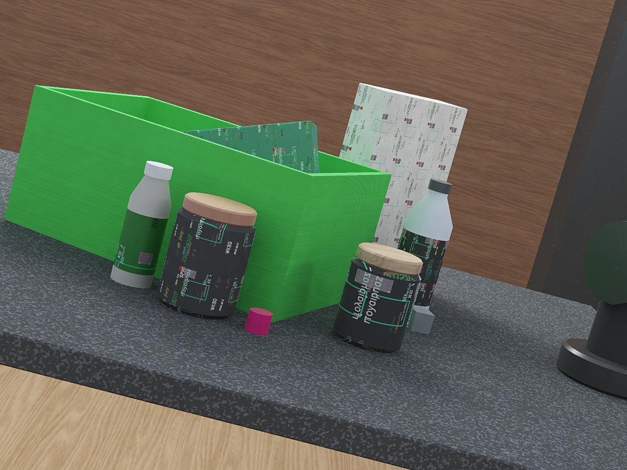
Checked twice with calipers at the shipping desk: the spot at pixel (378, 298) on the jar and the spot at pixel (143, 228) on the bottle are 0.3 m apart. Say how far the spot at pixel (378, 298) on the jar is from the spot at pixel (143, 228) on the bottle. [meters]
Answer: 0.3 m.
